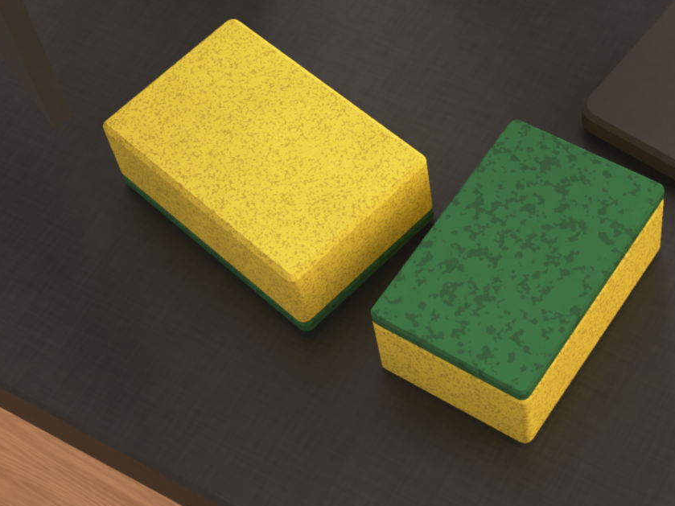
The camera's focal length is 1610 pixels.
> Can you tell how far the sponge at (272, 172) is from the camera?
60.7 cm
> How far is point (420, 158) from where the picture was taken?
60.1 cm
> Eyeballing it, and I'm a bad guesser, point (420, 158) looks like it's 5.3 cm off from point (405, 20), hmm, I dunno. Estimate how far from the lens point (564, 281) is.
56.4 cm
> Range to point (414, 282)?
57.2 cm
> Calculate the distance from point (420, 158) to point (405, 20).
10.9 cm
